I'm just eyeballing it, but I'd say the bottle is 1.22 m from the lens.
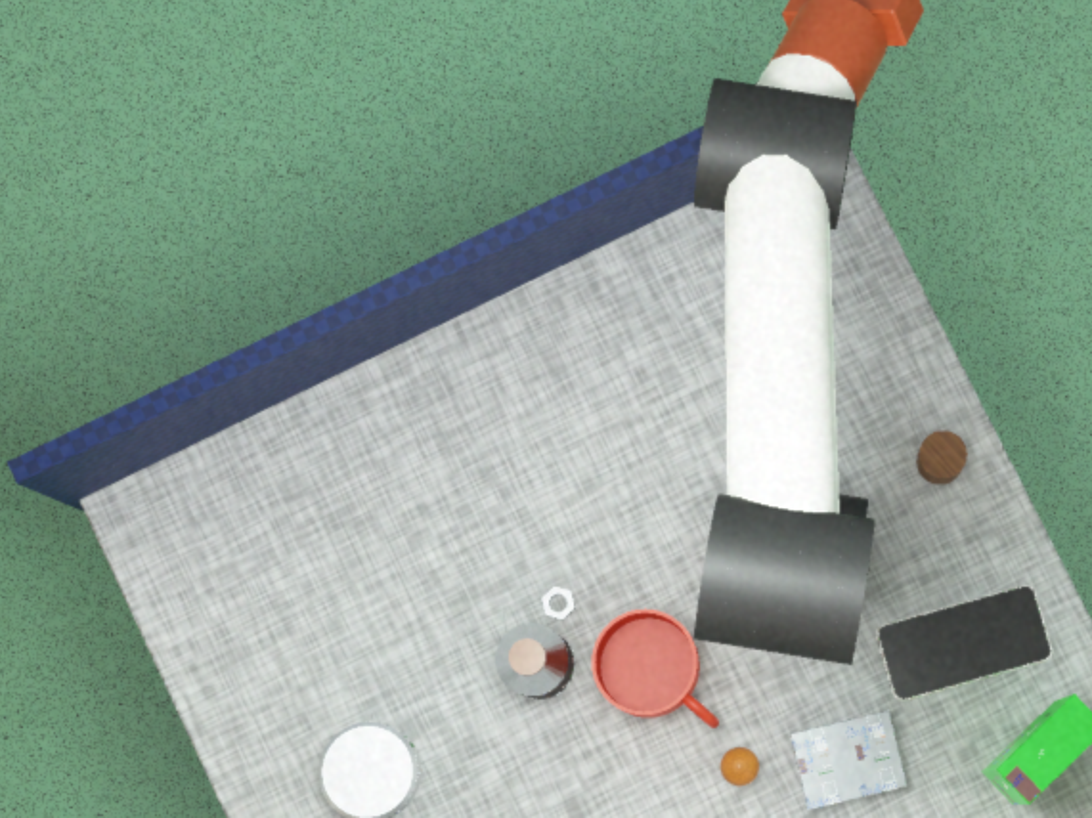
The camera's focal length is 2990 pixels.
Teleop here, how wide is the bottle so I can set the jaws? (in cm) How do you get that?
Depth ≈ 249.8 cm
Opposite edges: (499, 643), (571, 679)
Size in pixels = √((571 - 499)² + (679 - 643)²) = 80 px
True size = depth × size in pixels / focal length = 249.8 × 80 / 2990 = 6.7 cm
